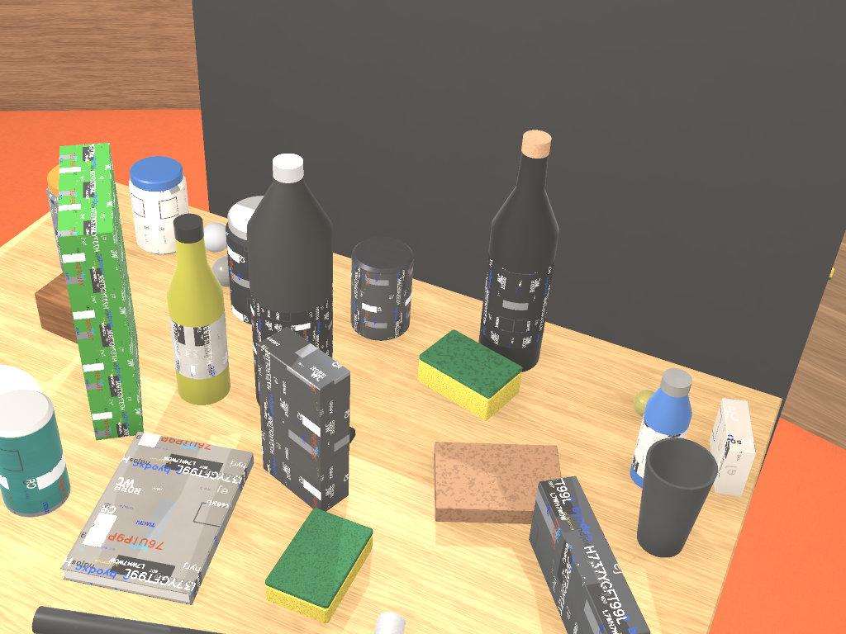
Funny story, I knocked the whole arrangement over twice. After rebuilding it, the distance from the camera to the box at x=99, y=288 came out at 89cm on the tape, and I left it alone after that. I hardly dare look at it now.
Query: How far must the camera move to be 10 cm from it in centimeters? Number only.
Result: 79
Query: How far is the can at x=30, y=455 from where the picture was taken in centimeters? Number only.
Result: 87.4
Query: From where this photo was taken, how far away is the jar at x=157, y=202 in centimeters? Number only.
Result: 116.4
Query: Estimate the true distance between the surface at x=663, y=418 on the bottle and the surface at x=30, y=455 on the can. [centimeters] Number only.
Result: 51.3
